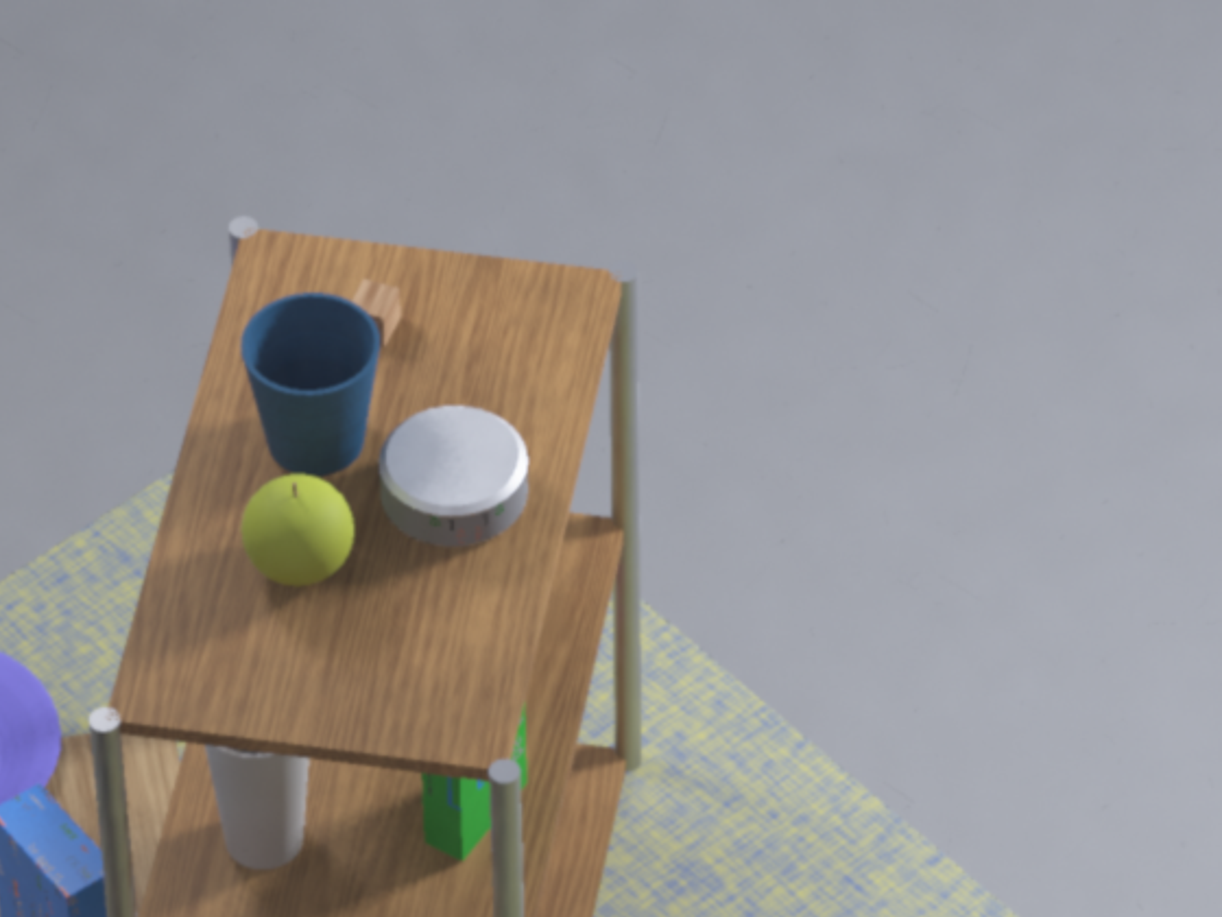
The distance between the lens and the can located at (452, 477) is 439 cm.
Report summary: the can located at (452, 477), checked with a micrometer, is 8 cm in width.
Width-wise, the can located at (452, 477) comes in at 8 cm.
